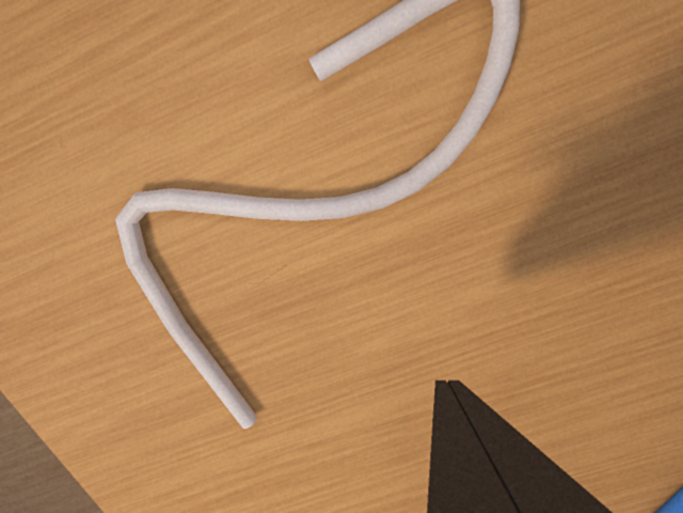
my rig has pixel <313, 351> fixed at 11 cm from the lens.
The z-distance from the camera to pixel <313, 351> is 11 cm.
